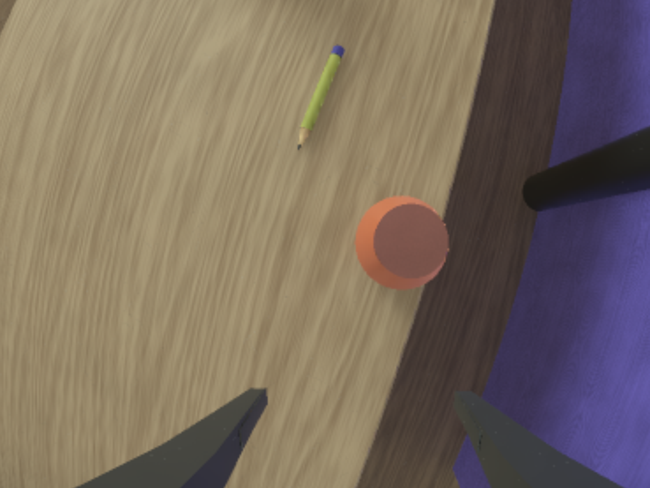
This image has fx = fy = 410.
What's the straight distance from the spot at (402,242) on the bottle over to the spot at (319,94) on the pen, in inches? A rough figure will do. 6 inches
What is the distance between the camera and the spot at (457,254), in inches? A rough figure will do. 34 inches
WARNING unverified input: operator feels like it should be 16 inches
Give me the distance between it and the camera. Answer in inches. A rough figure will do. 34 inches
